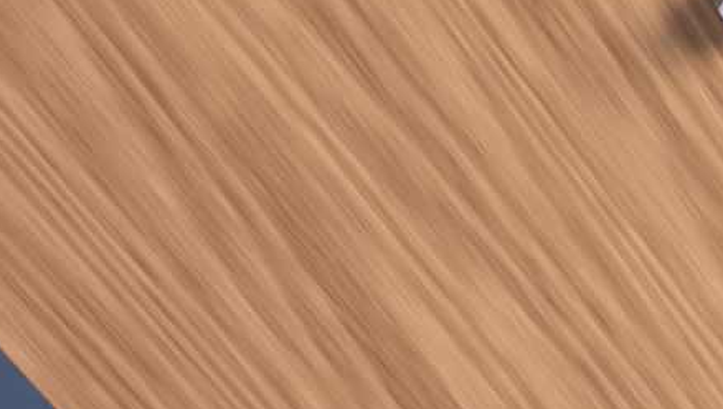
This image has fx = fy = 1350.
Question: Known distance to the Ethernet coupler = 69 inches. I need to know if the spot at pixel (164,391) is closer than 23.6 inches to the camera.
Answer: Yes.

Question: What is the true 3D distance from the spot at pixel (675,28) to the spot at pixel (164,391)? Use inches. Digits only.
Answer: 8.3

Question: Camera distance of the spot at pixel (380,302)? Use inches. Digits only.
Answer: 17.7

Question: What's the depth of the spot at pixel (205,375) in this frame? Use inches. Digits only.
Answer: 18.3

